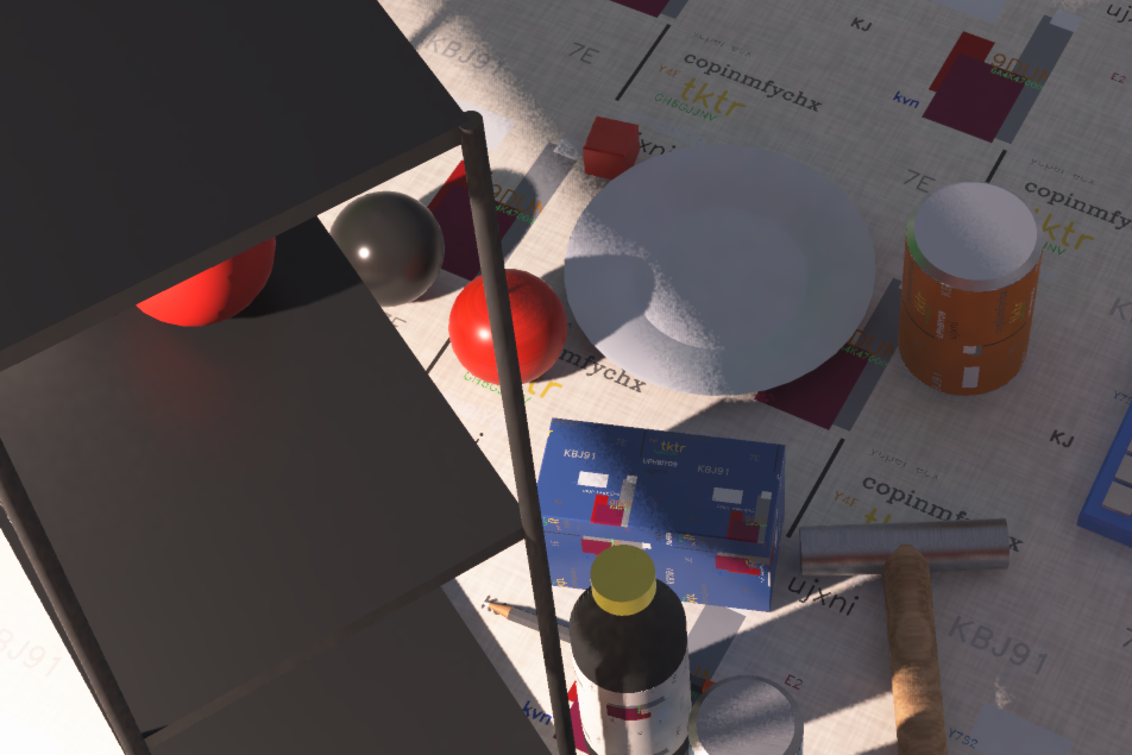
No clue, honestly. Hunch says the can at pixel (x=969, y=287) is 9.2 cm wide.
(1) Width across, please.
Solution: 7.1 cm
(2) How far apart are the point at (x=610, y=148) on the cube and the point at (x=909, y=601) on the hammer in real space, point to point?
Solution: 34.6 cm
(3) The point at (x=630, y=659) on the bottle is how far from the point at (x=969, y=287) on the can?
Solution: 28.4 cm
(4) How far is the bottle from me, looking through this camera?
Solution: 112.6 cm
